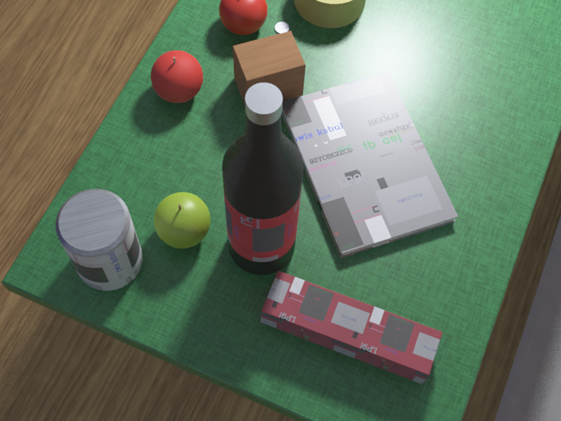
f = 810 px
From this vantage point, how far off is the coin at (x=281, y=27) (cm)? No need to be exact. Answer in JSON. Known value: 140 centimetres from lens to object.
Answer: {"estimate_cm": 140}
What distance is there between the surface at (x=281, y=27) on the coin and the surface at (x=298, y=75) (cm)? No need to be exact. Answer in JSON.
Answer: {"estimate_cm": 15}
